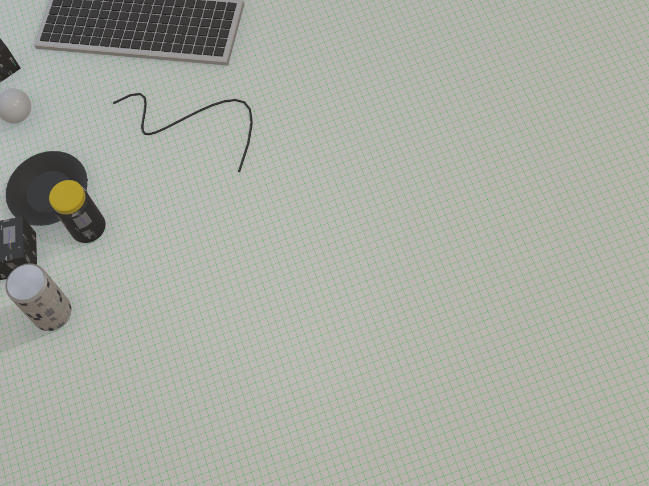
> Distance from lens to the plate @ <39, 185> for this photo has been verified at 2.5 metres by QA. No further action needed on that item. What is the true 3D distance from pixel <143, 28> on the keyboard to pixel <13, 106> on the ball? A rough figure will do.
approx. 0.3 metres
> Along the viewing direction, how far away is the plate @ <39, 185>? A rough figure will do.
2.5 metres
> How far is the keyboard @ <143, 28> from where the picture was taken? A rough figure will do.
approx. 2.6 metres
